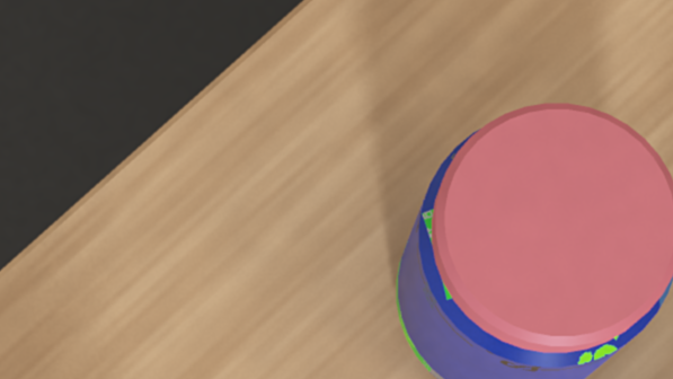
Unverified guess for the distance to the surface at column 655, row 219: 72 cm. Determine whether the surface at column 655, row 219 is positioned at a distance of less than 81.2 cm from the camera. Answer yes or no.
yes

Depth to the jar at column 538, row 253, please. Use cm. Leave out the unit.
53

